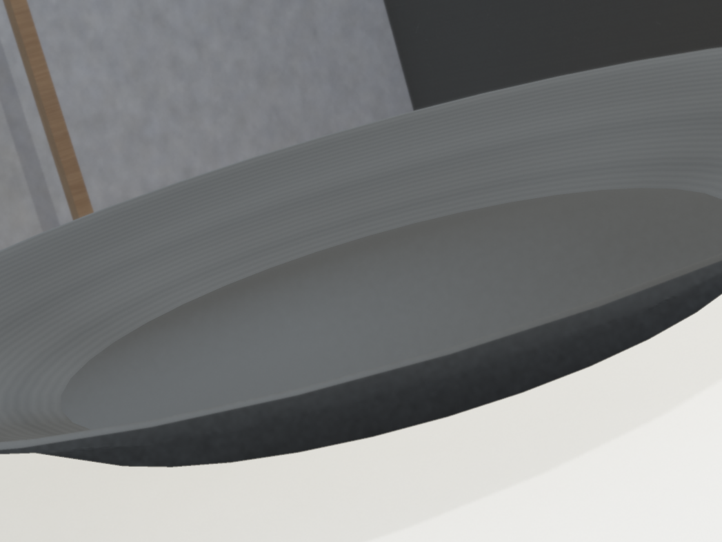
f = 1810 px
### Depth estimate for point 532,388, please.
Estimated at 26.9 cm.

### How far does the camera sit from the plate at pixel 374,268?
Depth: 36 cm.

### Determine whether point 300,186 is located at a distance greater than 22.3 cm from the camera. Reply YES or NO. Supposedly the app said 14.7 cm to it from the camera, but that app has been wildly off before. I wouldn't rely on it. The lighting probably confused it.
YES

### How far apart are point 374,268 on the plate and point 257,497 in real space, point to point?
It's about 11 cm.

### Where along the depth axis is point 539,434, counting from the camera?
It's roughly 24.9 cm from the lens.

